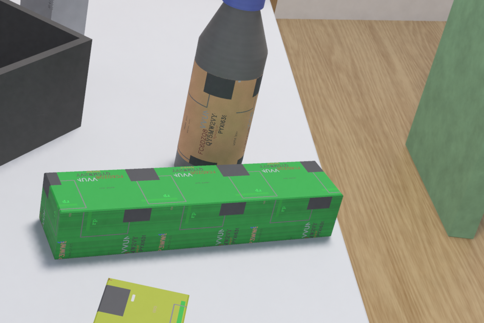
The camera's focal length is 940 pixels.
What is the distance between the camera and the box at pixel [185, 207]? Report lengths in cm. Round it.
Approx. 60cm
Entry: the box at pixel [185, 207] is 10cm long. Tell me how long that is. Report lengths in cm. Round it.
10cm
